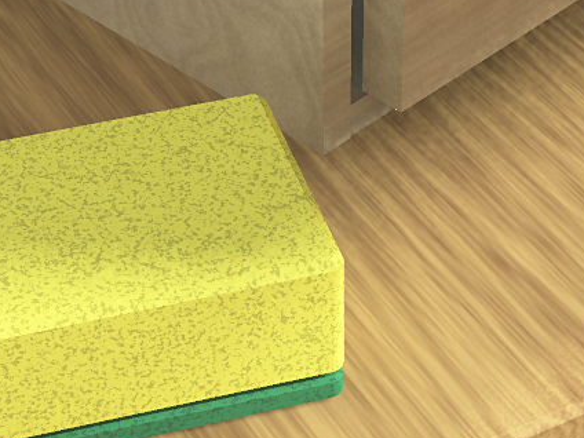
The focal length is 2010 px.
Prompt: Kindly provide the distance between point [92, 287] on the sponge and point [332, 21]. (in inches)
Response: I'd say 3.9in.

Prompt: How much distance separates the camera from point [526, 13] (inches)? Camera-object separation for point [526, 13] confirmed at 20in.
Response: That's 20in.

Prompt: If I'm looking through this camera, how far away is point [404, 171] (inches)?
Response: The depth is 19.2in.

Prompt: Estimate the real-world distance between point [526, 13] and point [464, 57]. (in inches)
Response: 0.9in

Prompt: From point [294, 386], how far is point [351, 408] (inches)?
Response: 0.5in

